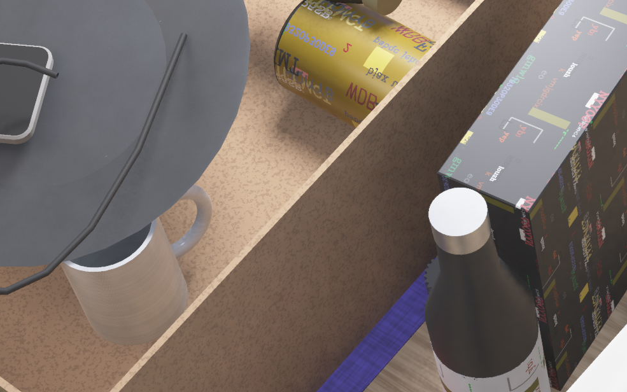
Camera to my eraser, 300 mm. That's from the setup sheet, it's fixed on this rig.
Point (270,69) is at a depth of 1466 mm.
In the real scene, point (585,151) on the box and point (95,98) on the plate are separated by 338 mm, point to point.
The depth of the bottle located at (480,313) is 1131 mm.
